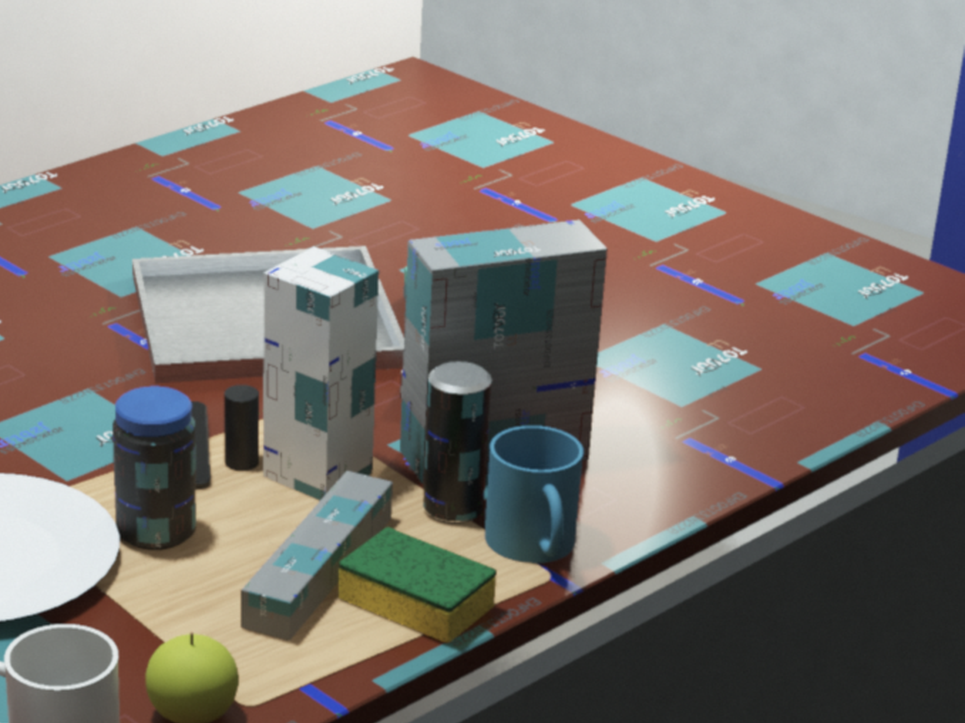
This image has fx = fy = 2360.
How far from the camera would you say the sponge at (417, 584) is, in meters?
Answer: Around 1.88 m
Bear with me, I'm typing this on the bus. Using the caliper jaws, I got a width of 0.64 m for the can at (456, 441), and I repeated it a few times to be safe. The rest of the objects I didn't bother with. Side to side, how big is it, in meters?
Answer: 0.64 m can't be right. It looks like about 0.05 m.
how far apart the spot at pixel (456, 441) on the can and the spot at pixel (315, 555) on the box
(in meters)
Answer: Around 0.17 m
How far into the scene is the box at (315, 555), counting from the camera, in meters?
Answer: Around 1.92 m
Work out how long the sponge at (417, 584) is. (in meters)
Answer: Around 0.12 m
